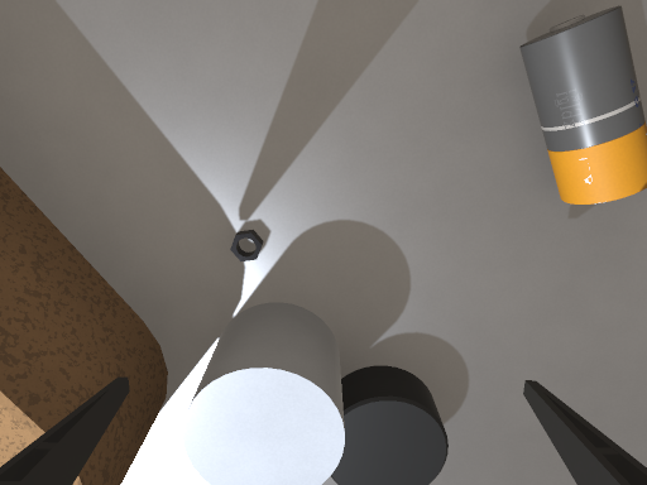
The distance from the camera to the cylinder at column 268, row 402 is 0.129 metres.
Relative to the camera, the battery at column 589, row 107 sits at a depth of 0.124 metres.
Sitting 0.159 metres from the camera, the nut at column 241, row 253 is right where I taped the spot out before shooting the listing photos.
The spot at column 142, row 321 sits 0.169 metres from the camera.
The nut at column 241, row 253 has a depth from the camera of 0.159 metres.
